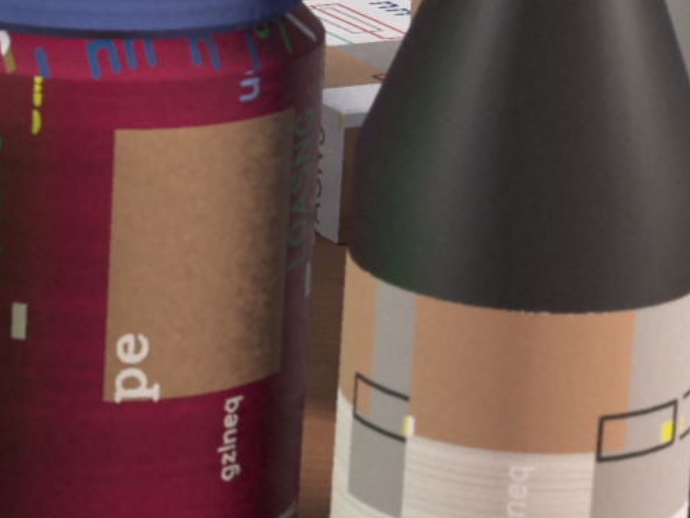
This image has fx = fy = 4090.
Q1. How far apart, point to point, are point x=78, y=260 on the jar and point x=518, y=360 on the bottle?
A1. 0.097 m.

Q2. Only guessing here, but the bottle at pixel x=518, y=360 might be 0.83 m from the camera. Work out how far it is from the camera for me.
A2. 0.538 m.

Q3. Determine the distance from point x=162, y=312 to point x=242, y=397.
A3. 0.022 m.

